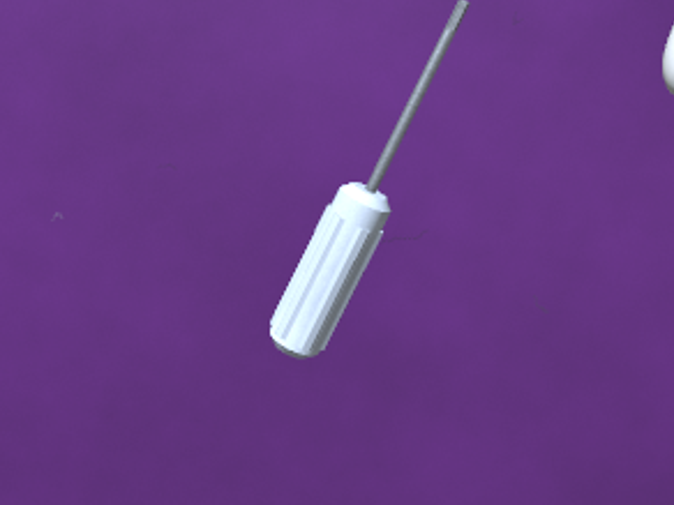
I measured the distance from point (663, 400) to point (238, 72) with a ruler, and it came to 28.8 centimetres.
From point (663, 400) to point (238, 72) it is 28.8 centimetres.
